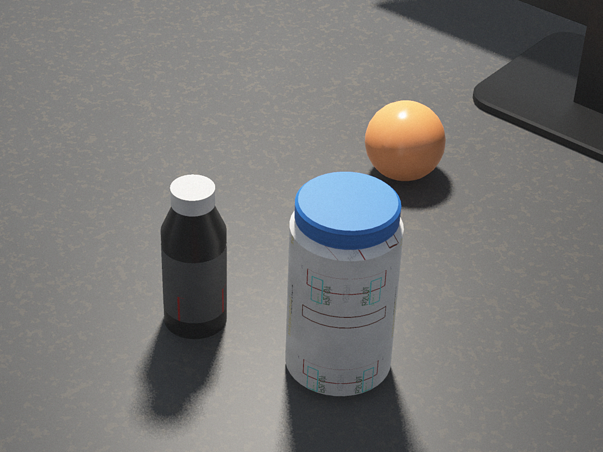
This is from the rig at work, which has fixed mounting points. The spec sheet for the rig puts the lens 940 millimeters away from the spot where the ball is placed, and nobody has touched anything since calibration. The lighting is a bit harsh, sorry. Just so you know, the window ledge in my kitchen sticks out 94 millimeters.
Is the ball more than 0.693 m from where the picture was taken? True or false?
True.
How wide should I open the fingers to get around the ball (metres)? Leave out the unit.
0.056
